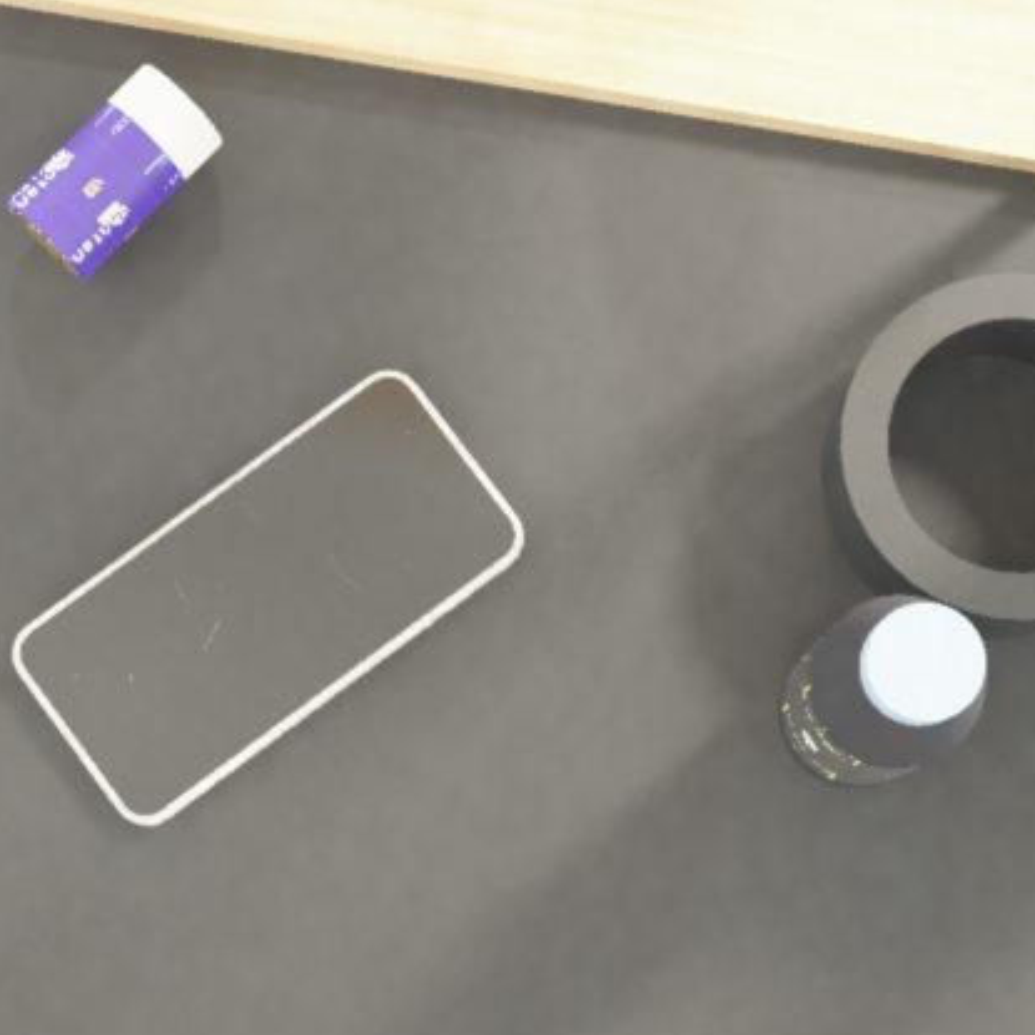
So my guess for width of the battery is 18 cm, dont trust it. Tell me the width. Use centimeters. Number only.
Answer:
3
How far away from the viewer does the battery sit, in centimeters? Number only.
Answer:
79
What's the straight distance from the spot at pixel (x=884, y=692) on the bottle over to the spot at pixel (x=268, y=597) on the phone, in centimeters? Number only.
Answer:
22
